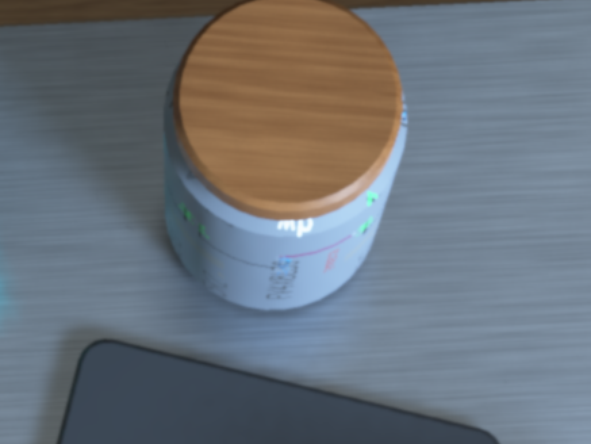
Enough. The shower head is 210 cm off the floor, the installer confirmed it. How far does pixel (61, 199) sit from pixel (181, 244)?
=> roughly 5.6 cm
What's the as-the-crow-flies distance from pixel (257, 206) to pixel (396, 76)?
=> roughly 5.7 cm
